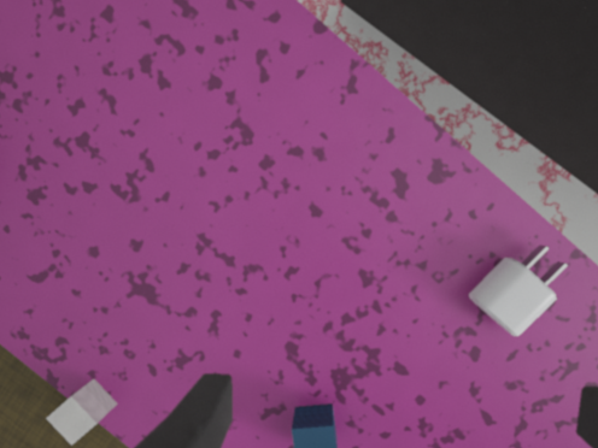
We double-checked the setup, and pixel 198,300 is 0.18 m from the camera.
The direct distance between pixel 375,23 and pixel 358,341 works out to 0.745 m.
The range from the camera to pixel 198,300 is 0.18 m.
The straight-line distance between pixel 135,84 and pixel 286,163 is 0.076 m.
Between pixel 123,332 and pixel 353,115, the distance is 0.15 m.
